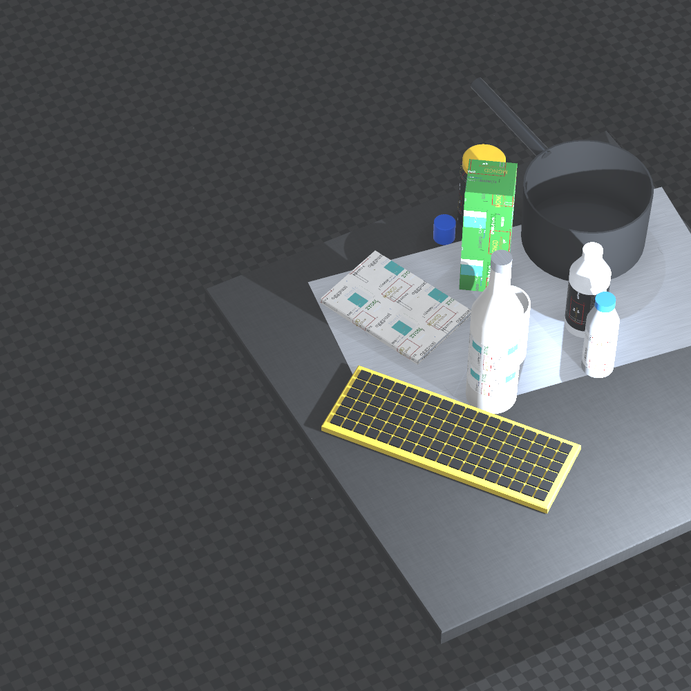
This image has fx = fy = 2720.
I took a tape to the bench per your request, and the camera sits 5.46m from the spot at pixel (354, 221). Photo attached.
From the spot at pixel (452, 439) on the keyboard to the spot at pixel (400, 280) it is 0.33m.
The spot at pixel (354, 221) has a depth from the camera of 5.46m.
